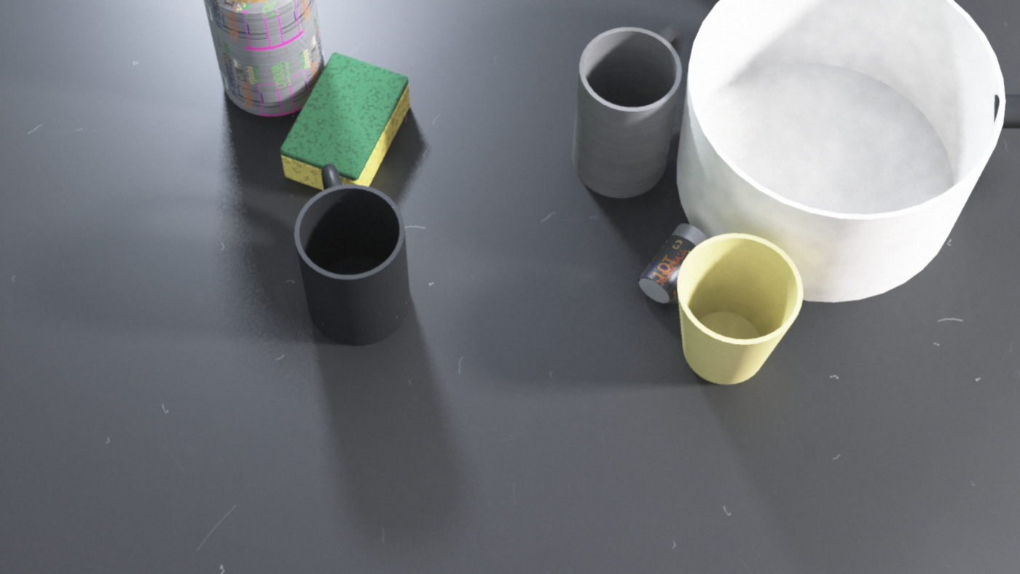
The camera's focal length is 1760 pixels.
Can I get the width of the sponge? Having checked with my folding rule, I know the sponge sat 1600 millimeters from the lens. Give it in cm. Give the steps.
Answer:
Depth = 160.0 cm (given)
Edge pixels: (304, 105), (387, 148)
Size in the image = sqrt((387 - 304)^2 + (148 - 105)^2) = 93 px
Real size = depth * size in the image / focal length = 160.0 * 93 / 1760 = 8.5 cm
